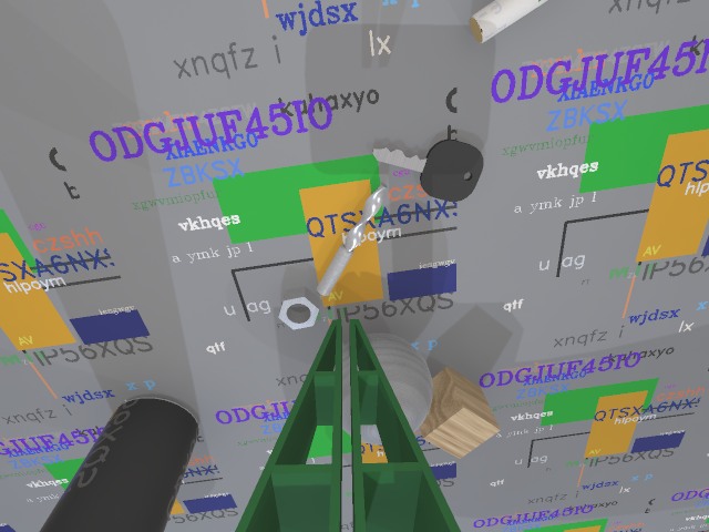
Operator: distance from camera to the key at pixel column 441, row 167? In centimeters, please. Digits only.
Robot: 17
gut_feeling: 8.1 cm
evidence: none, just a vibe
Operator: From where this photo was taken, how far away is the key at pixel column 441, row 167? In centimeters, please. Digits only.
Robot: 17
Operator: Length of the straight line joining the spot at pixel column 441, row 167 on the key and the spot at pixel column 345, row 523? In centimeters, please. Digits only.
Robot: 30.3
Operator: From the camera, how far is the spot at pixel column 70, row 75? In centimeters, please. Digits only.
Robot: 14.7
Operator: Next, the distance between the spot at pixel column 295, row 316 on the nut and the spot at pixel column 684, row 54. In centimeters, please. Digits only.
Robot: 21.3
